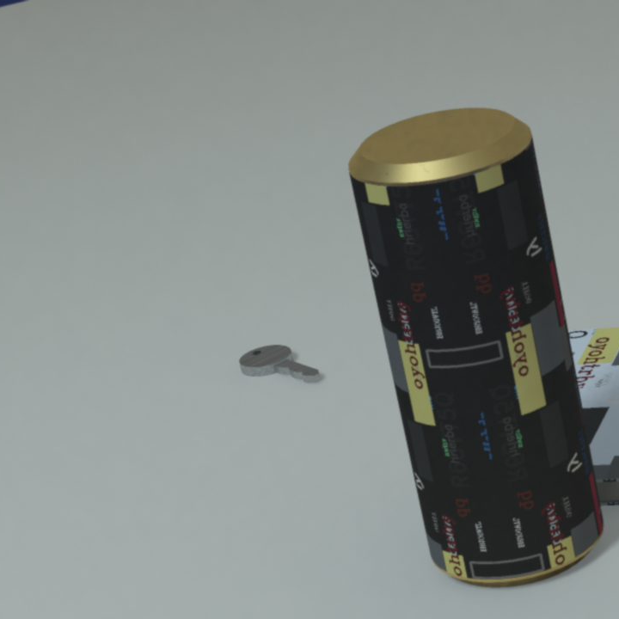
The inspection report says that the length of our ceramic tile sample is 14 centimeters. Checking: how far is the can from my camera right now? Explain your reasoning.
Actual span ~ 14.0 cm
Endpoints: (432, 113), (526, 584)
Span in the image = sqrt((526 - 432)**2 + (584 - 113)**2) = 480 px
Focal length ~ 2650 px
Depth = focal length * actual span / span in the image = 2650 * 14.0 / 480 = 77.3 cm
